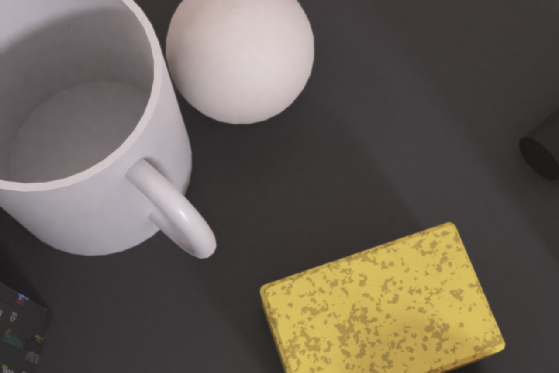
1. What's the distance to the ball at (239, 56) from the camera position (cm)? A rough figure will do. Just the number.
34
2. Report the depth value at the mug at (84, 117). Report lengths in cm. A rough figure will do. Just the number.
39
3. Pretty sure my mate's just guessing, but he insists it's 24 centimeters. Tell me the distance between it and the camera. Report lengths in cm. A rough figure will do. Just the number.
39
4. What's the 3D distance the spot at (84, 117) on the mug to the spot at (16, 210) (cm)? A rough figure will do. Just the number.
9
